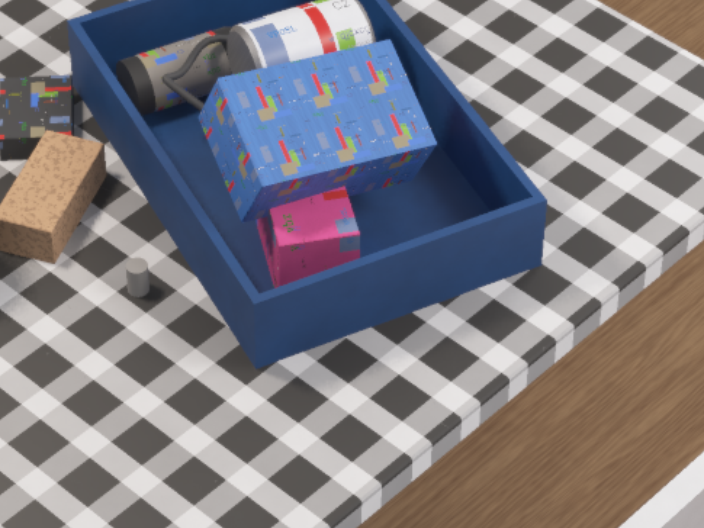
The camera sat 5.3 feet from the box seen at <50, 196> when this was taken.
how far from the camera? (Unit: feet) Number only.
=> 5.3
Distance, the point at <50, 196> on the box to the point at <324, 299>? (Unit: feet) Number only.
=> 0.6
